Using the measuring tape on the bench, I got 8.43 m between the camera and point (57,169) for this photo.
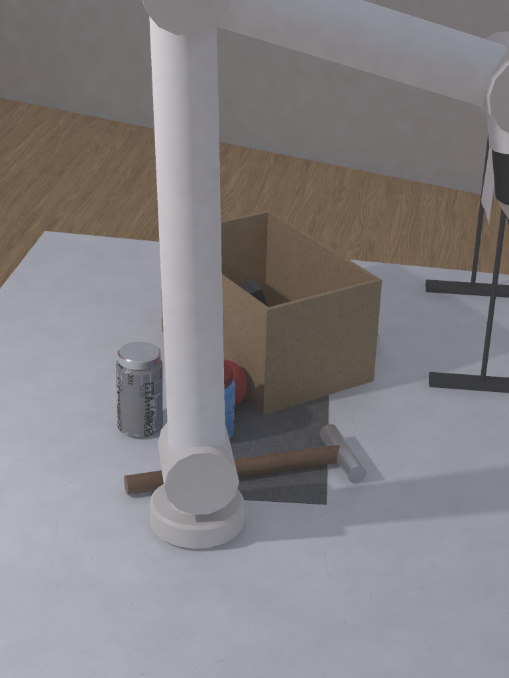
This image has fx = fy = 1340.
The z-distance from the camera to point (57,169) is 8.43 m.
